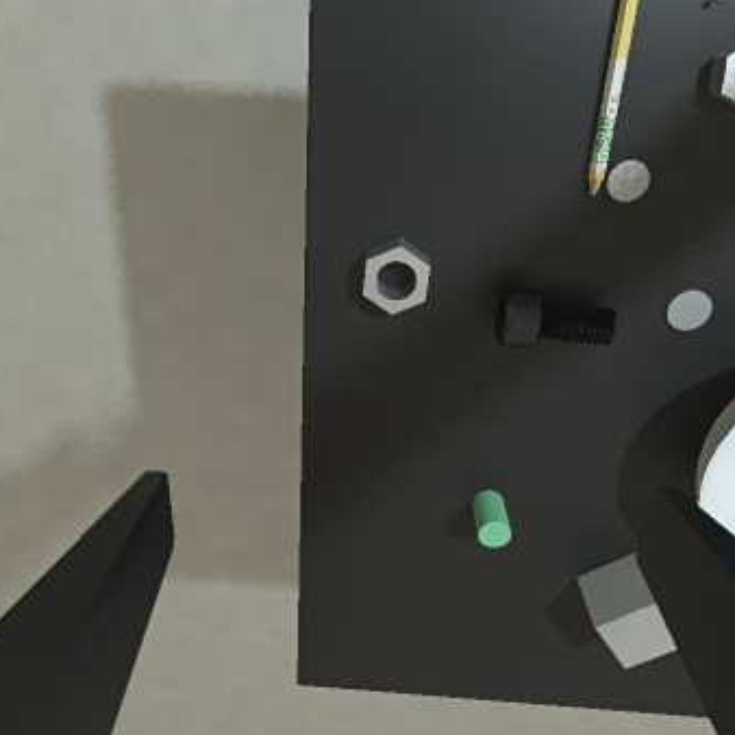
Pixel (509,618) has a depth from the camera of 45.2 cm.
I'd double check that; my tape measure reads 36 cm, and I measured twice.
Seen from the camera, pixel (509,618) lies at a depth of 36 cm.
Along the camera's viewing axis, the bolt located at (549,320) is 25.9 cm out.
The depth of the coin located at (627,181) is 24.9 cm.
